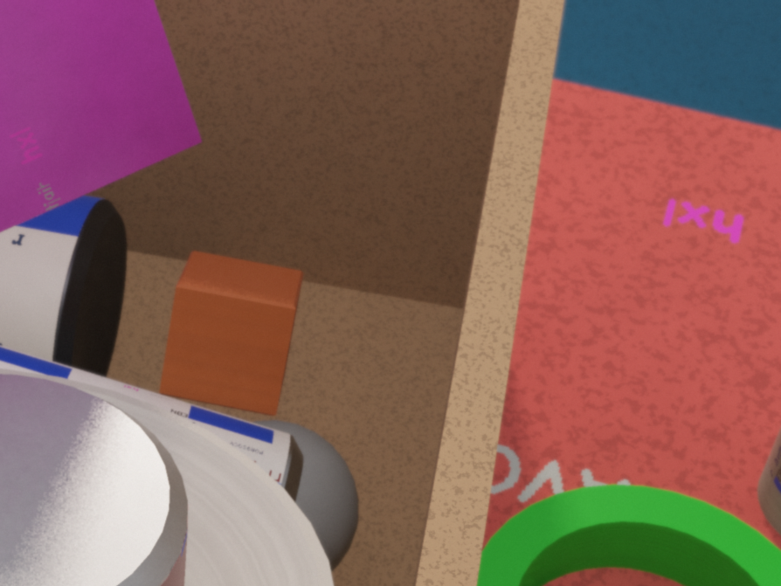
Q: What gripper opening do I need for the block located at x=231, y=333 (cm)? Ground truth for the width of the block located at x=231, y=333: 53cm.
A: Roughly 3.2cm. The 53cm figure must have the wrong number or unit.
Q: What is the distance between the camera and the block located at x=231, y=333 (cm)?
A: 44.4cm
